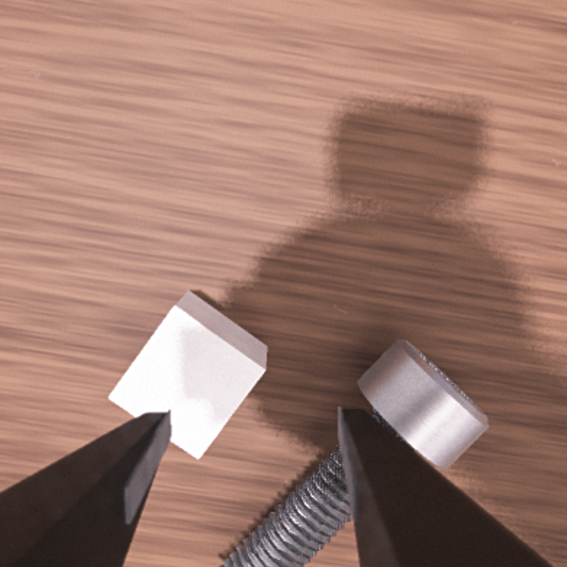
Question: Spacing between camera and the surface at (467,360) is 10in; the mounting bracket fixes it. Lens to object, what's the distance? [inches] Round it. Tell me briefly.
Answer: The depth is 10in.

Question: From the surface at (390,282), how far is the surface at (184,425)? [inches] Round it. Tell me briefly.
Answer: I get 4in.

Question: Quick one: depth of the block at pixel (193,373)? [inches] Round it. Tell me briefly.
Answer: That's 9in.

